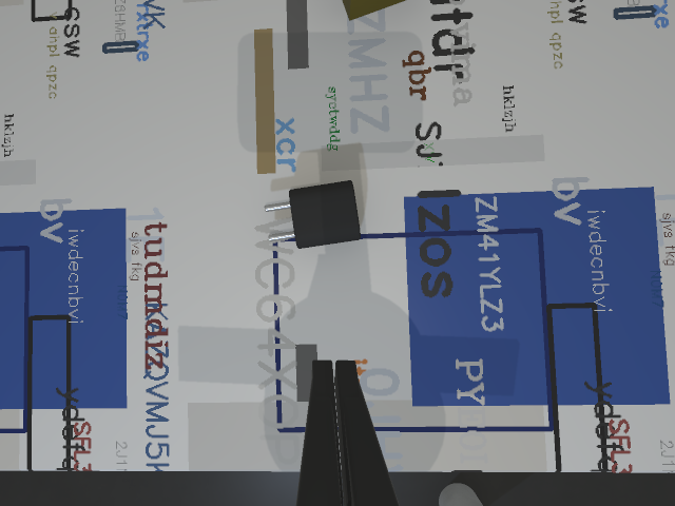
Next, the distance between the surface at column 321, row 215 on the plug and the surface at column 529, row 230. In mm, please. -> 133 millimetres
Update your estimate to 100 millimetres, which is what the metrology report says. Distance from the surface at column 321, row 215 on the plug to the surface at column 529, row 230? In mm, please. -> 100 millimetres
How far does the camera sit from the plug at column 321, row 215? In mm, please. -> 194 millimetres
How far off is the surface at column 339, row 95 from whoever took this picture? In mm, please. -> 214 millimetres
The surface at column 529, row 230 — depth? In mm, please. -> 211 millimetres
